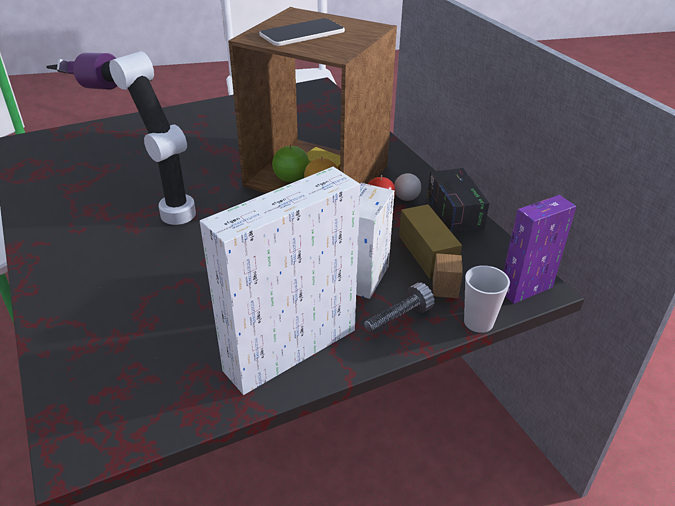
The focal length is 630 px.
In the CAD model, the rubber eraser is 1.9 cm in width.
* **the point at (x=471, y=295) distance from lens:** 98 cm
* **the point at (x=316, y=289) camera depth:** 91 cm
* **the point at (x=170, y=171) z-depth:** 119 cm
